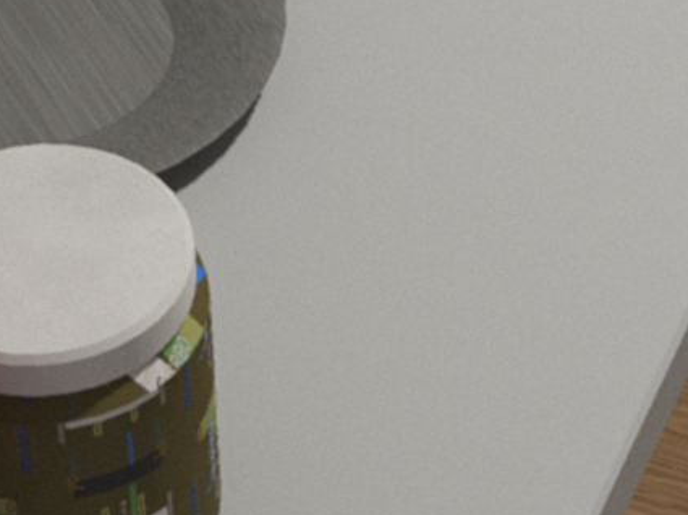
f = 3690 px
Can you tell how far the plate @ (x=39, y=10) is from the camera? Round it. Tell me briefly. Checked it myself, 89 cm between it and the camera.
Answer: 89 cm.
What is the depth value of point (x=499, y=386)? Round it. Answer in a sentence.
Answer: That's 81 cm.
